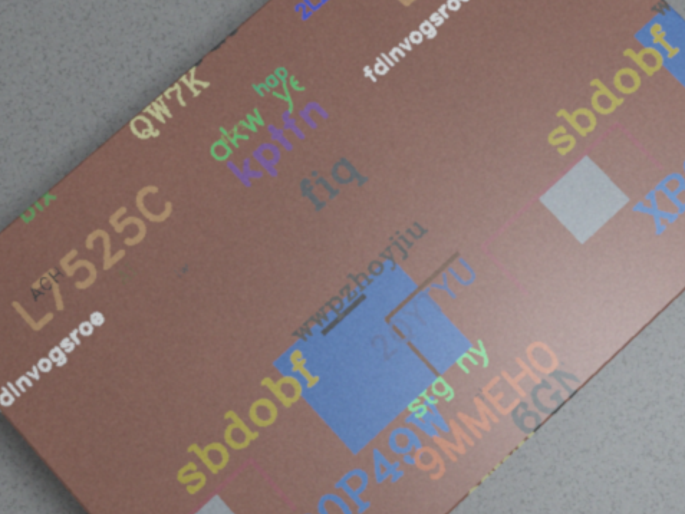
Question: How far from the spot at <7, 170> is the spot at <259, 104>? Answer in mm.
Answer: 87 mm

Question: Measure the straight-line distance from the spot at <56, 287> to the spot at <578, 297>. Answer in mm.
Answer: 155 mm

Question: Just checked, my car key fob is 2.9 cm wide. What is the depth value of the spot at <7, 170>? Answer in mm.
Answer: 426 mm

